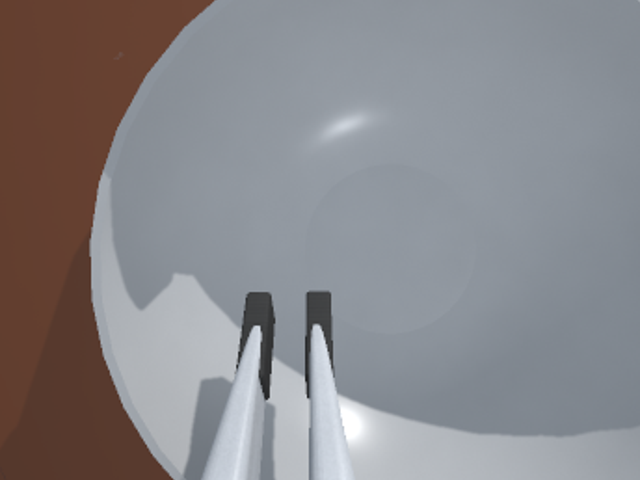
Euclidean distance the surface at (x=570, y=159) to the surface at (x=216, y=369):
16 cm
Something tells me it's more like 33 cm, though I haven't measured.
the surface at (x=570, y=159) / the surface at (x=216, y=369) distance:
16 cm
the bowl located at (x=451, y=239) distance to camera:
18 cm
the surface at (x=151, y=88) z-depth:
11 cm
